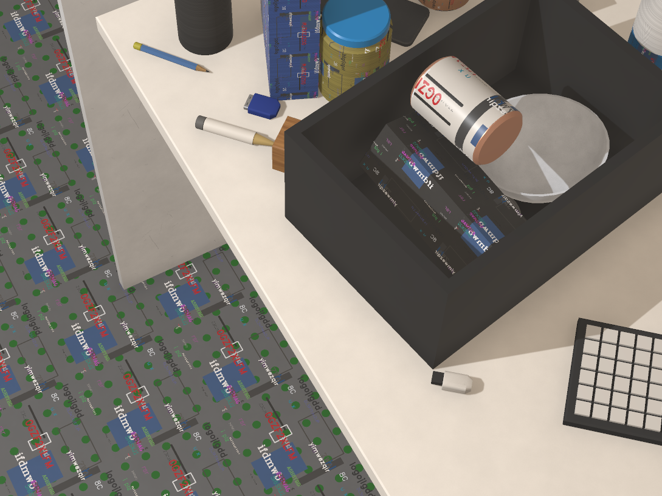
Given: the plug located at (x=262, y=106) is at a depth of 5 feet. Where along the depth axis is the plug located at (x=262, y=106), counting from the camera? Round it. 5 feet.
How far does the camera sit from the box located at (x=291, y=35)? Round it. 5 feet.
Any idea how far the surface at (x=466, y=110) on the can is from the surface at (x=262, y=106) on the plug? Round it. 1 foot.
